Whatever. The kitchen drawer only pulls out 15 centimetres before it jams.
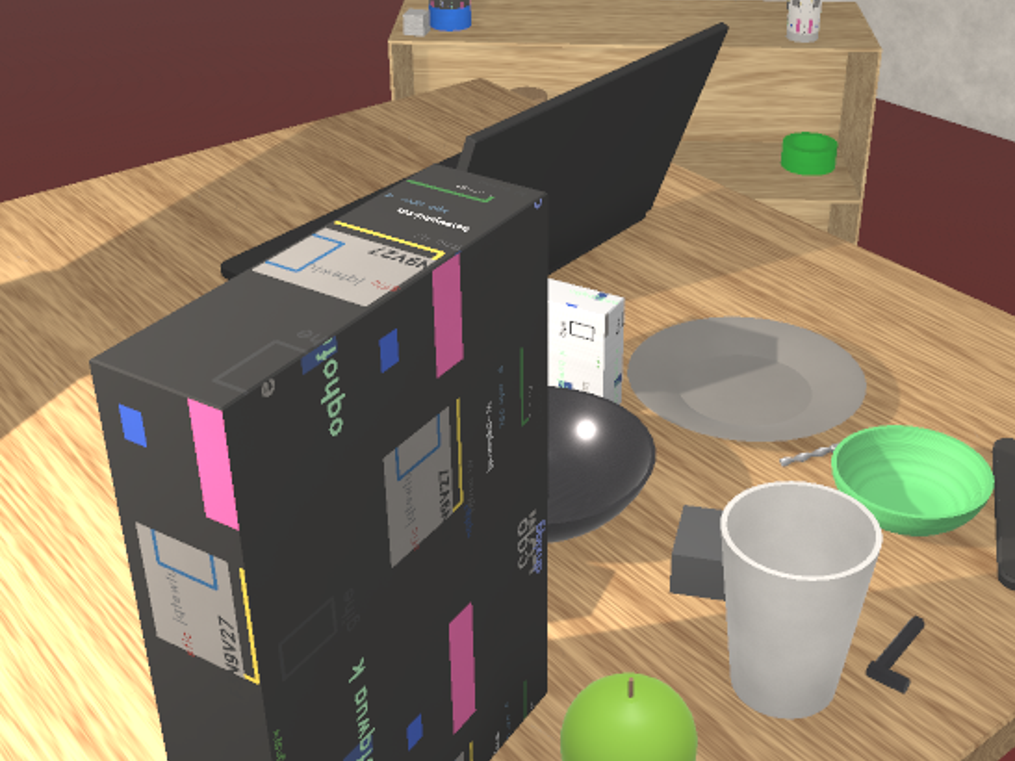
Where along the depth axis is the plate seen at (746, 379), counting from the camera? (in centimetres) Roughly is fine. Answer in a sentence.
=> The distance between the lens and the plate seen at (746, 379) is 99 centimetres.
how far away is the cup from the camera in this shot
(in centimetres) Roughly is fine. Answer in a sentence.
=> The z-distance from the camera to the cup is 66 centimetres.
